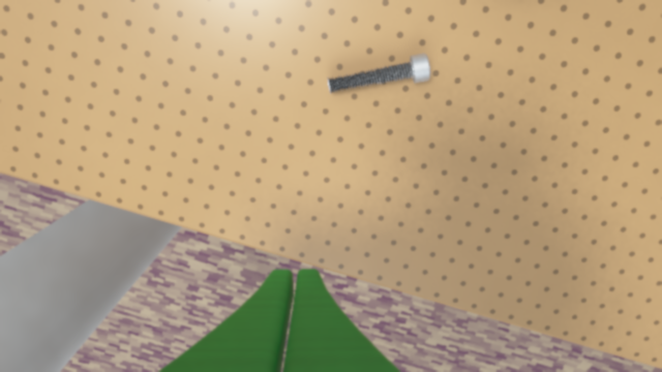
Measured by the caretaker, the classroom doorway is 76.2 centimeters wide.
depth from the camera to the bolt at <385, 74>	21 centimeters
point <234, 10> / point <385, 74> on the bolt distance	7.5 centimeters
